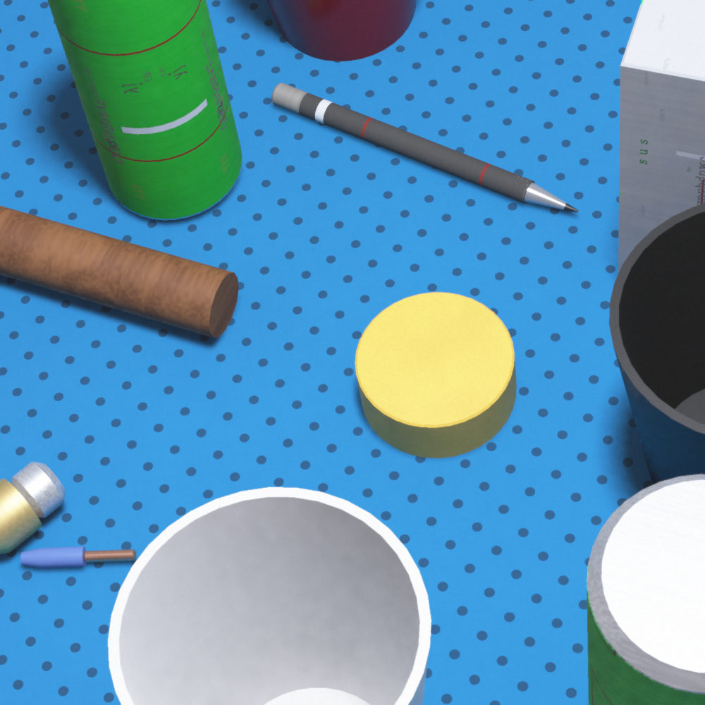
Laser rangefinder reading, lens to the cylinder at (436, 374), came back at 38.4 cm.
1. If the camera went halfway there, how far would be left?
19.2 cm.
